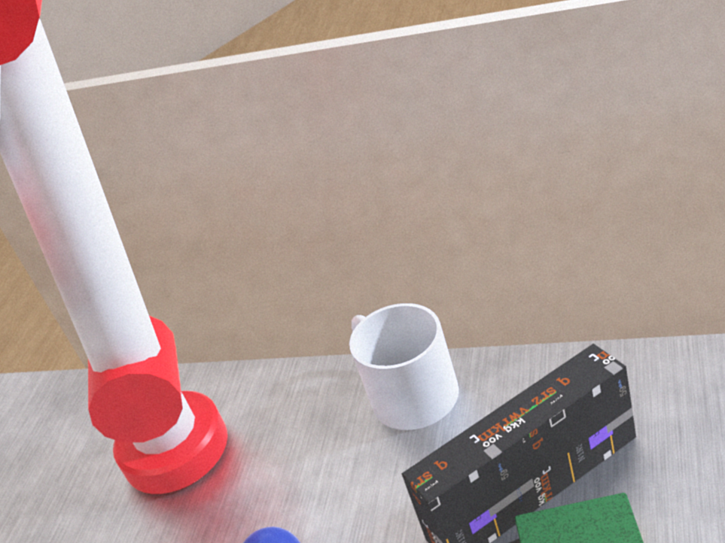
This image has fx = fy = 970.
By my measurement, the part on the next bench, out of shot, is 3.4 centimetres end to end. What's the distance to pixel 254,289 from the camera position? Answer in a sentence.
The camera sees pixel 254,289 at a depth of 130.6 centimetres.
